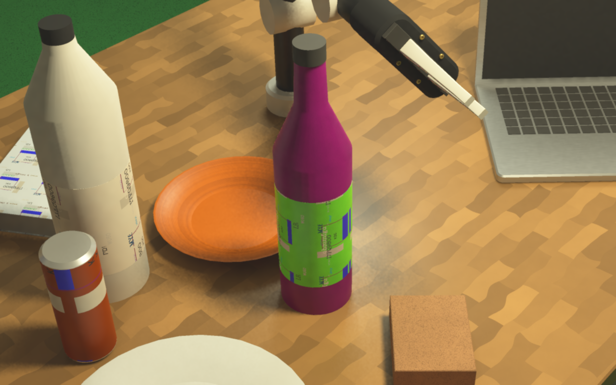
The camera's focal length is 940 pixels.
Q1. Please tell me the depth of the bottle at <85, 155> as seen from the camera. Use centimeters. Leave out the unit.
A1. 88.5

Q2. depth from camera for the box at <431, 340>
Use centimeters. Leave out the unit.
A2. 90.7

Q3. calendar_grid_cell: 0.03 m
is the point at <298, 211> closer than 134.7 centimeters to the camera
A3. Yes

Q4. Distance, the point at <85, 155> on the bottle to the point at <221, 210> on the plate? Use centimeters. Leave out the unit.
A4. 25.8

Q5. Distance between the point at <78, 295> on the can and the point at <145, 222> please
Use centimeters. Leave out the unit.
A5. 23.9

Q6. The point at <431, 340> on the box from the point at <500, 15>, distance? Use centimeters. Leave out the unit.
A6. 52.9

